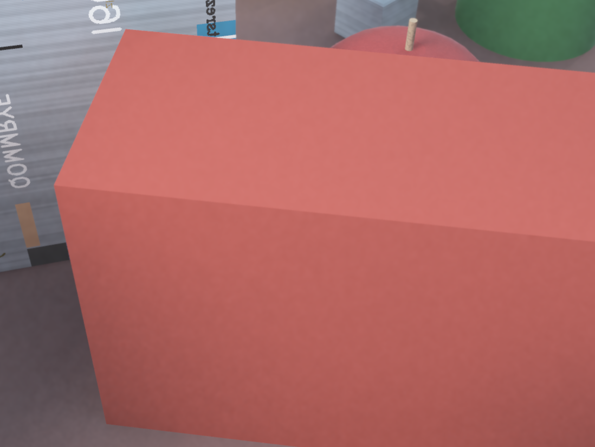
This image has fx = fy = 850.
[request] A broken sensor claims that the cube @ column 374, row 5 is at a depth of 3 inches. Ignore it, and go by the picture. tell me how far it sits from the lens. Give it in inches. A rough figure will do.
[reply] 14 inches
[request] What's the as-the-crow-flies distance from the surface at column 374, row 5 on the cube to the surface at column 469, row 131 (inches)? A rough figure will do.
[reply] 7 inches
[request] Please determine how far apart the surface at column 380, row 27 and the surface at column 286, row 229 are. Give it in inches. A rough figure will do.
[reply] 5 inches
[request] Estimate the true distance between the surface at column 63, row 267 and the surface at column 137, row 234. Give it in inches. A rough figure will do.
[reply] 4 inches
